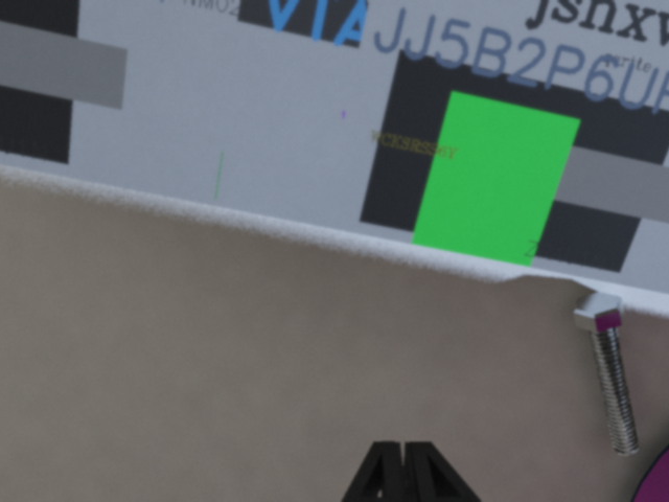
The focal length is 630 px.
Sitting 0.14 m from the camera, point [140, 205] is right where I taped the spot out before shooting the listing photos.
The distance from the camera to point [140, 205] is 0.14 m.
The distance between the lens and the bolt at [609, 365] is 0.15 m.
